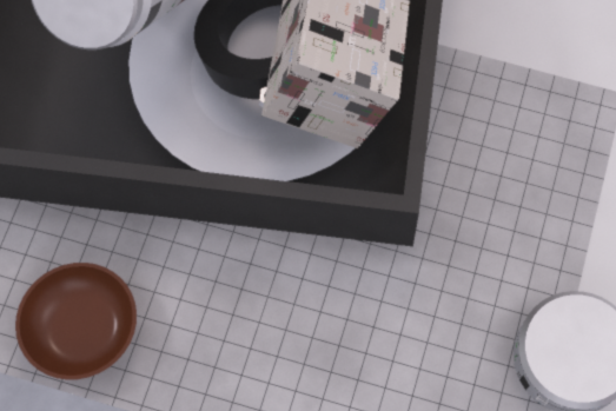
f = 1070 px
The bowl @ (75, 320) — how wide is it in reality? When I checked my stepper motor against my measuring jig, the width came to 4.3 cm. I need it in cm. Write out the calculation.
Distance from the camera ~ 76.6 cm
Edges: (15, 321), (136, 321)
Size in the image = 136 - 15 = 121 px
Real size = distance from the camera * size in the image / focal length = 76.6 * 121 / 1070 = 8.7 cm
